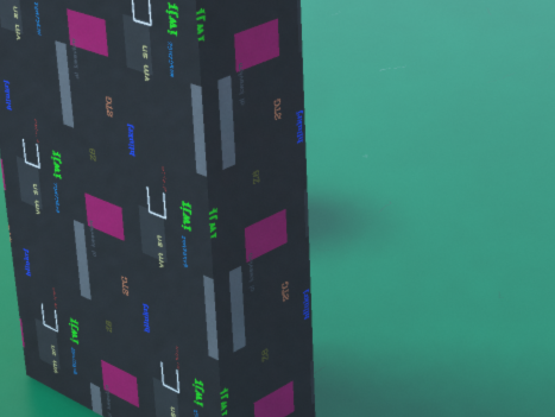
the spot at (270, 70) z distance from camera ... 40.7 cm.
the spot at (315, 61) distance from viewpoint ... 74.3 cm.
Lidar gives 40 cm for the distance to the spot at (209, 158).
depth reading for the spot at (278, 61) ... 40.9 cm.
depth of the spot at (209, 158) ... 40 cm.
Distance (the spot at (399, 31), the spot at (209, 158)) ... 39 cm.
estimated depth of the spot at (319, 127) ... 67 cm.
